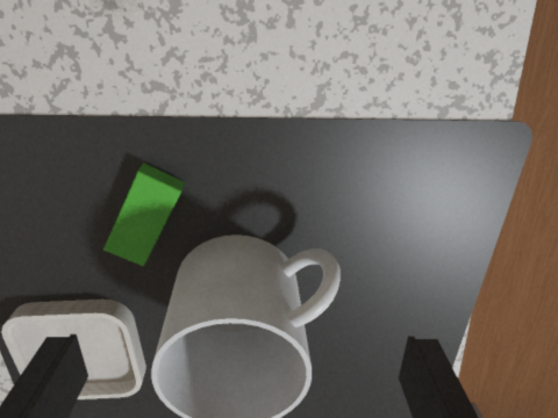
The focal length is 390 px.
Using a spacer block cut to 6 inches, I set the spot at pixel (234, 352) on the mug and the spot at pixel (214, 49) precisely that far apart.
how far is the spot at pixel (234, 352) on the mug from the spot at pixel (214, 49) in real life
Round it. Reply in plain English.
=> The straight-line distance between the spot at pixel (234, 352) on the mug and the spot at pixel (214, 49) is 6 inches.
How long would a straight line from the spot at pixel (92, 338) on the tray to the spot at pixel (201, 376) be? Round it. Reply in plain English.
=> From the spot at pixel (92, 338) on the tray to the spot at pixel (201, 376) it is 3 inches.
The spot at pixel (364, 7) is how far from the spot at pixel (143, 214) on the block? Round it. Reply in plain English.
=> Going straight from the spot at pixel (143, 214) on the block to the spot at pixel (364, 7) covers 5 inches.
